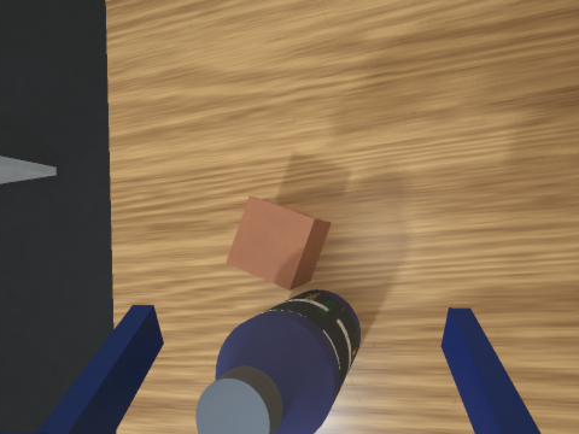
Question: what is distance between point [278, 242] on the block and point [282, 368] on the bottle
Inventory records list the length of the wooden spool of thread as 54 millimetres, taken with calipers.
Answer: 83 millimetres.

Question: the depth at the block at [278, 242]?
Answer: 214 millimetres.

